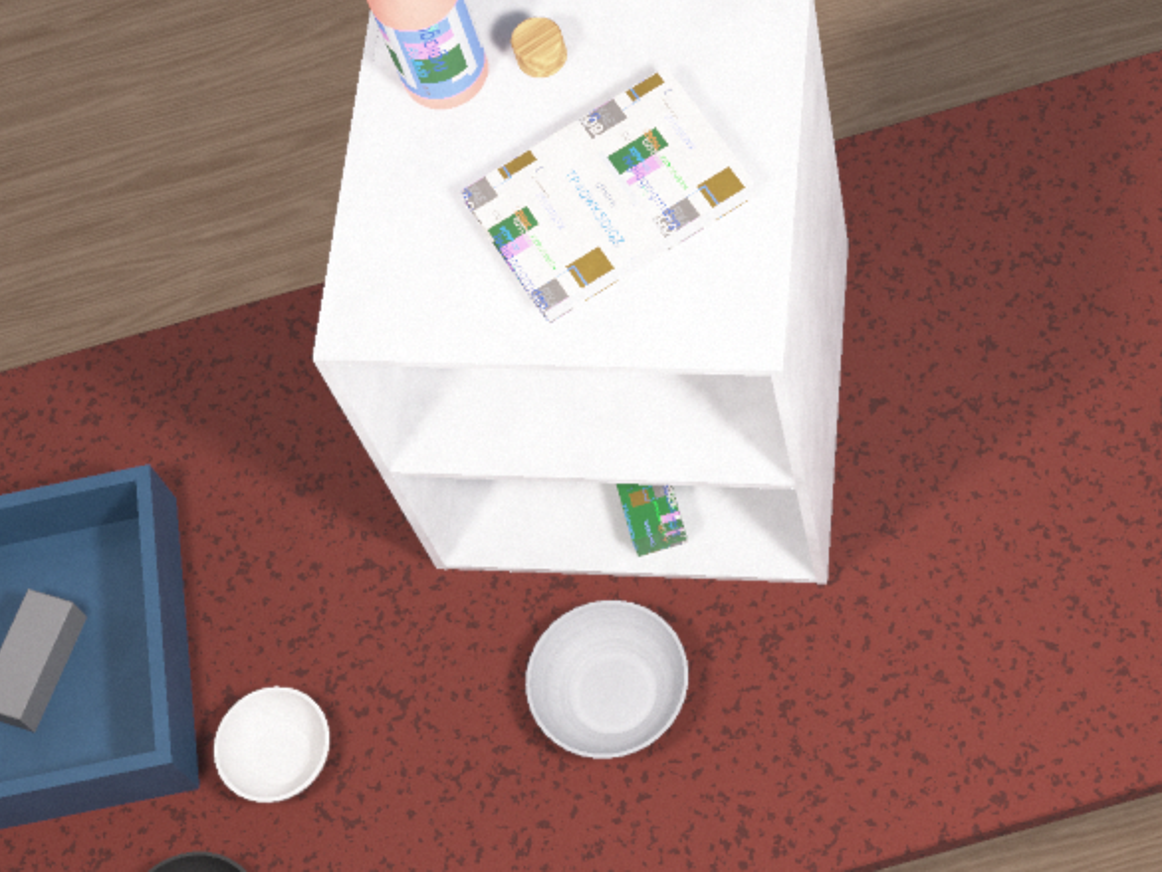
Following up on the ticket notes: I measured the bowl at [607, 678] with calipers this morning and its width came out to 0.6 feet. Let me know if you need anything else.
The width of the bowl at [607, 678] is 0.6 feet.
